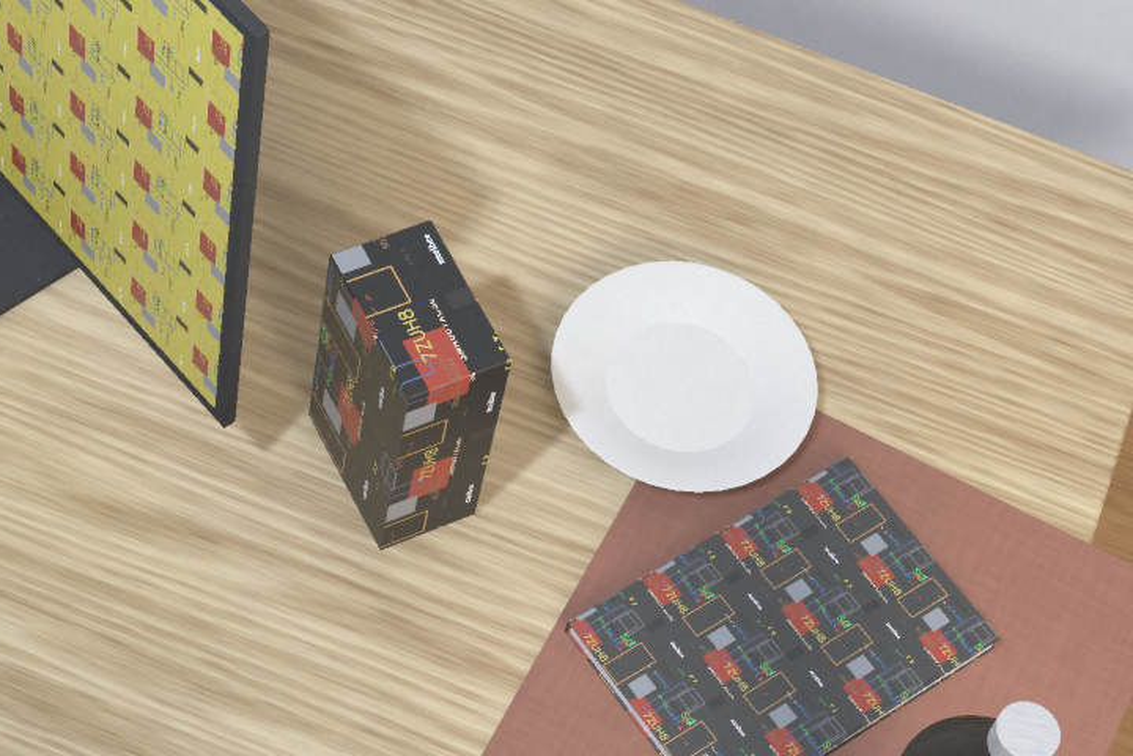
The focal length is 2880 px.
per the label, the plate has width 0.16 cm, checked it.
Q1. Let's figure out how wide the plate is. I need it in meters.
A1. That 0.16 cm doesn't fit this picture. I'd estimate 0.16 metres.

